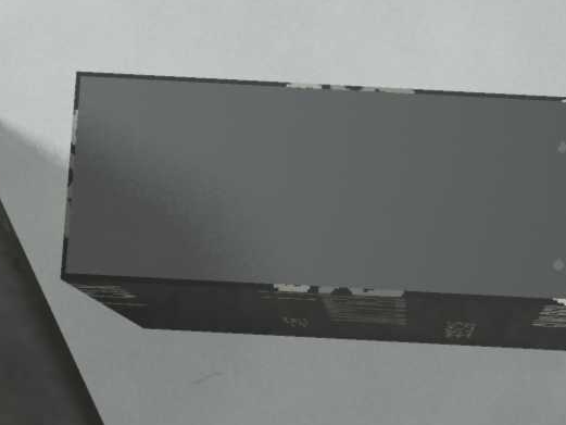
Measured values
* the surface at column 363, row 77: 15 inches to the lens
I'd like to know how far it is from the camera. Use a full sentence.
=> Seen from the camera, the surface at column 363, row 77 lies at a depth of 15 inches.
